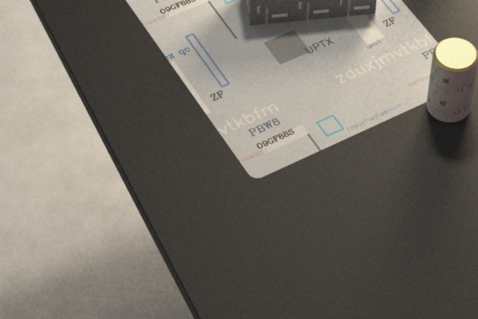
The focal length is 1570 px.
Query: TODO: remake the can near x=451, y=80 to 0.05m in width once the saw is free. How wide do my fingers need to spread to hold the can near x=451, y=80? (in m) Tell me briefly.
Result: Looks like 0.06m.
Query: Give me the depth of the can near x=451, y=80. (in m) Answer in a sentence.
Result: The depth is 2.26m.
